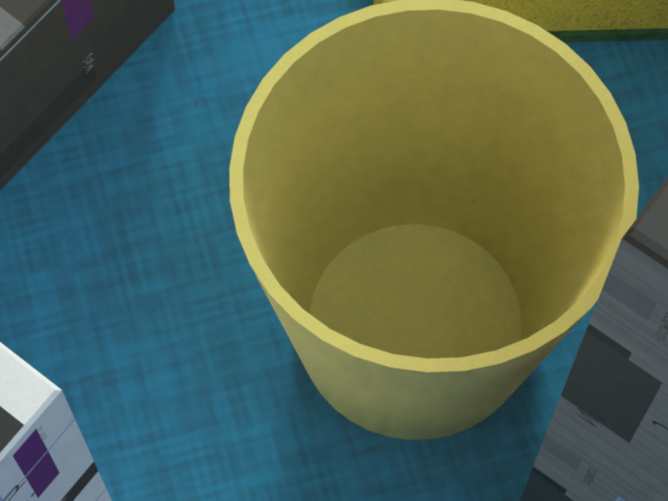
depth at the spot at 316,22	532 mm
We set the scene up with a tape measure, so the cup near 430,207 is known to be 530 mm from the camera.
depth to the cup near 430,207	530 mm
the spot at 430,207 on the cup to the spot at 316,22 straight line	77 mm
